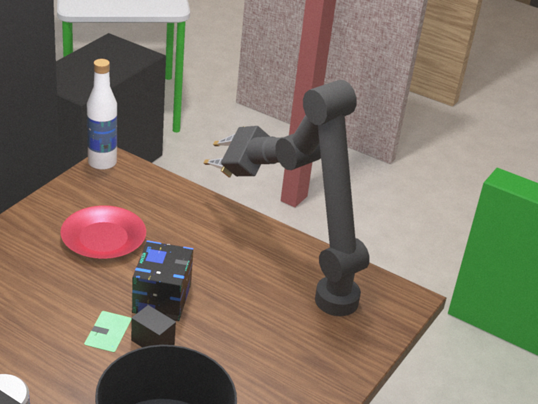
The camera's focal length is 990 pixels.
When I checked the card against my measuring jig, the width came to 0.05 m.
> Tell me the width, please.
0.05 m
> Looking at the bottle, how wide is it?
0.06 m
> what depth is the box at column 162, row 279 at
1.59 m
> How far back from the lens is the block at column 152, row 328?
1.54 m
